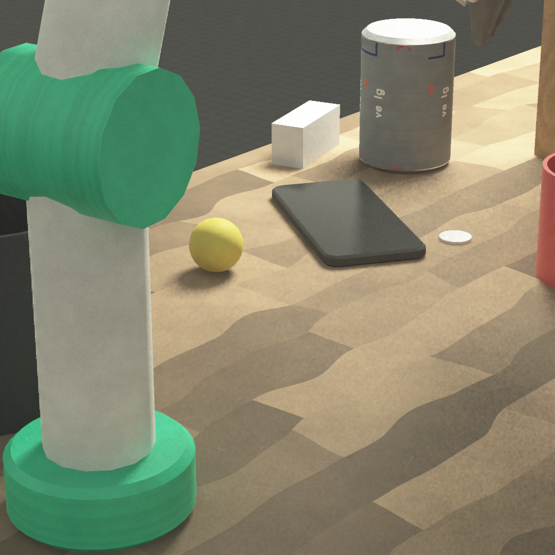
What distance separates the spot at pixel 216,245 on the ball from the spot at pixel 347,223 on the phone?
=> roughly 12.5 cm
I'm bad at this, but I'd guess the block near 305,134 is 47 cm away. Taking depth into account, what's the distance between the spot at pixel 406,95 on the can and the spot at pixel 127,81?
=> roughly 58.1 cm
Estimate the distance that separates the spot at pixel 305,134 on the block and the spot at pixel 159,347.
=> roughly 35.4 cm
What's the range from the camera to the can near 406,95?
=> roughly 122.6 cm
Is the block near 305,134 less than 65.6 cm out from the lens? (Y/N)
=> N
